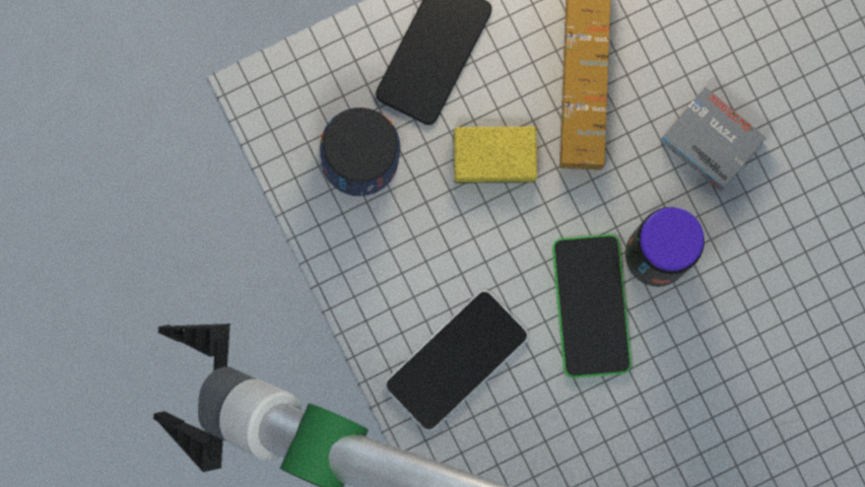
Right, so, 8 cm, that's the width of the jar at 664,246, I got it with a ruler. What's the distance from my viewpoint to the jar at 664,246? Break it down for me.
Physical size = 8.0 cm (given)
Edges: (641, 223), (688, 270)
Size in the image = √((688 - 641)² + (270 - 223)²) = 66 px
Focal length ≈ 2880 px
Depth = focal length × physical size / size in the image = 2880 × 8.0 / 66 = 349.1 cm
